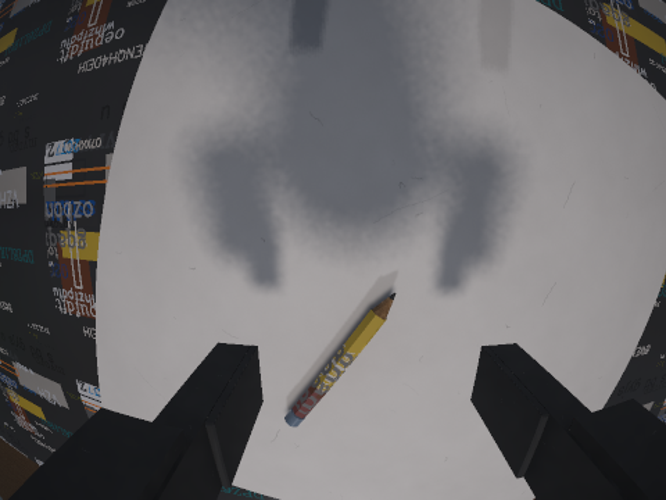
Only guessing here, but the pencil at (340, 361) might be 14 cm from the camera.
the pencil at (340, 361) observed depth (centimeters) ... 16
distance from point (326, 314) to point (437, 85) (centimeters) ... 13
